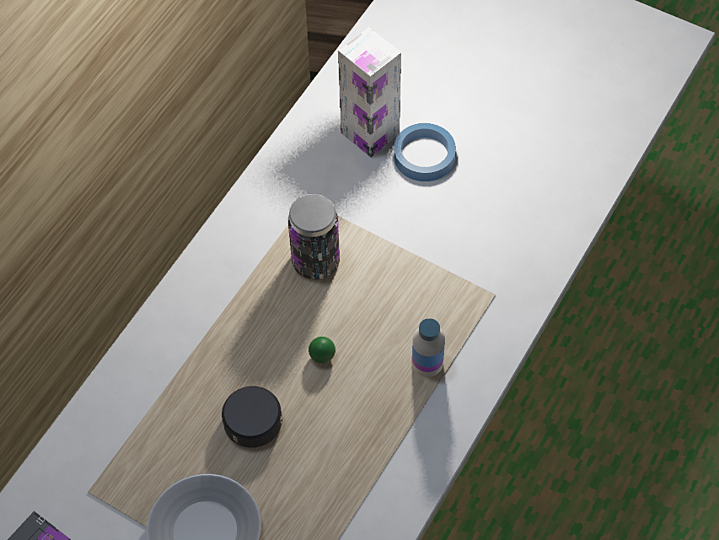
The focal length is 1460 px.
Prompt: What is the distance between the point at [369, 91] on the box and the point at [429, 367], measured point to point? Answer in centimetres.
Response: I get 43 centimeters.

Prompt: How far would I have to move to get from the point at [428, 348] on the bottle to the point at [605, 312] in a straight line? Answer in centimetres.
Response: 120 centimeters

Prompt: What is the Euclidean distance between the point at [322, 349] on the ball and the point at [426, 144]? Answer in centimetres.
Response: Just about 43 centimeters.

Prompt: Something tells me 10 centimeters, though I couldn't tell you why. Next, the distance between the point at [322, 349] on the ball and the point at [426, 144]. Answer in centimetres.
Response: approx 43 centimeters

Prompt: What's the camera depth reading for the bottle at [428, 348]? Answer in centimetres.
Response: That's 209 centimeters.

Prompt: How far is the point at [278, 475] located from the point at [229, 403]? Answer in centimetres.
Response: That's roughly 12 centimeters.

